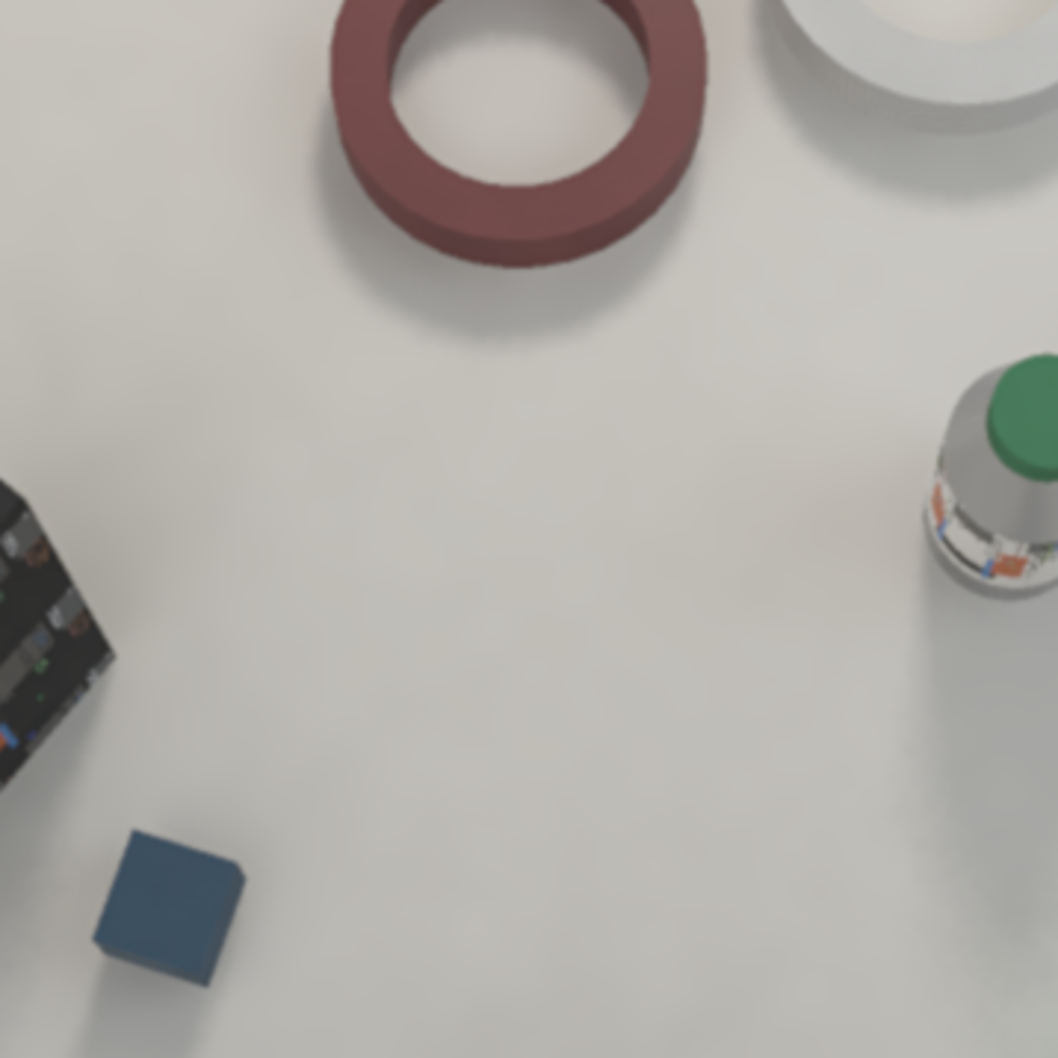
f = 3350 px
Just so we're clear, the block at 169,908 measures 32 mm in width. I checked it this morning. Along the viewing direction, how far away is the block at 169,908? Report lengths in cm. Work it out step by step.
Physical span = 3.2 cm (from the question)
Edge pixels: (111, 888), (229, 927)
Apparent span = √((229 - 111)² + (927 - 888)²) = 124 px
Depth = focal length × physical span / apparent span = 3350 × 3.2 / 124 = 86.5 cm
